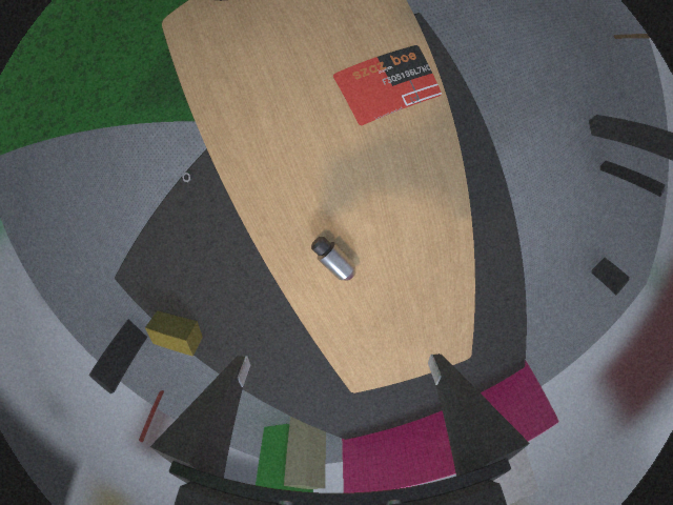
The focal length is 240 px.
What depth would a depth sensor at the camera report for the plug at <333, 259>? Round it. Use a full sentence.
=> The z-distance from the camera to the plug at <333, 259> is 0.22 metres.
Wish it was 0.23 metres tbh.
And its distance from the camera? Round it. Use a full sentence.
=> The camera depth at the plug at <333, 259> is 0.22 metres.
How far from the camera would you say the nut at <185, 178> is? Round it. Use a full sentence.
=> The camera sees the nut at <185, 178> at a depth of 0.2 metres.
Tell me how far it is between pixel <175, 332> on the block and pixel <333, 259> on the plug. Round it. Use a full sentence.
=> The segment joining pixel <175, 332> on the block and pixel <333, 259> on the plug has a length of 0.25 metres.
